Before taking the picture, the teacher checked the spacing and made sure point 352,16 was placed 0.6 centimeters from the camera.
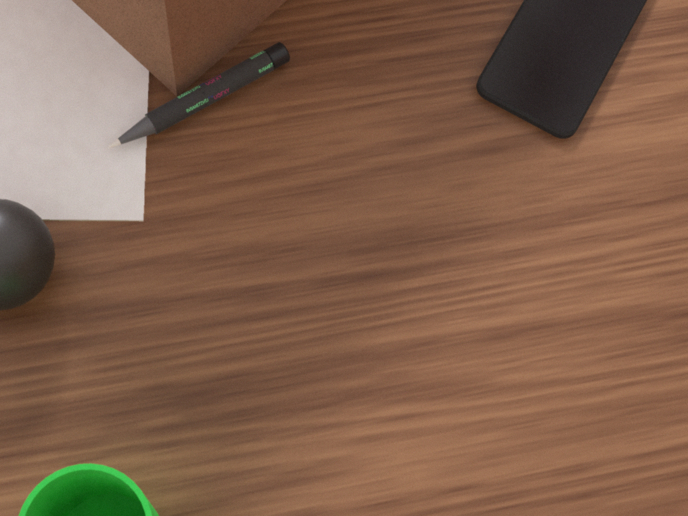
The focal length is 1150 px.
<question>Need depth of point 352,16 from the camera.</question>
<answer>It looks closer to 79.2 centimeters, so I'd double-check that 0.6 centimeters.</answer>
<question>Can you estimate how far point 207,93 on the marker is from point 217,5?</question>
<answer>Roughly 6.4 centimeters in a straight line.</answer>
